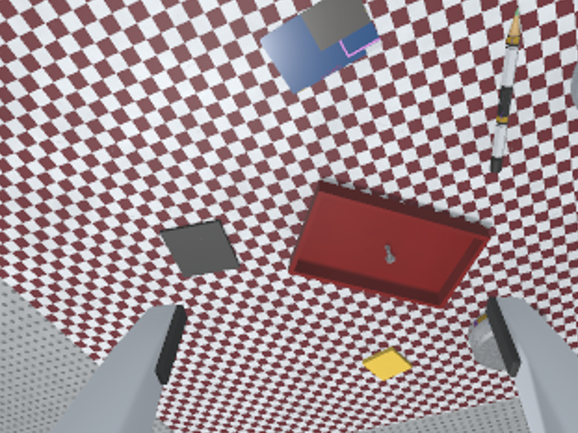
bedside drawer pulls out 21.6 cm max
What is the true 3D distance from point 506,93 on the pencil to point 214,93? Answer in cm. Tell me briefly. Looks like 25 cm.
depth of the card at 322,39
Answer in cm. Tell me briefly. Depth: 37.4 cm.
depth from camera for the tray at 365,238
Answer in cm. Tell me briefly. It's 48.8 cm away.
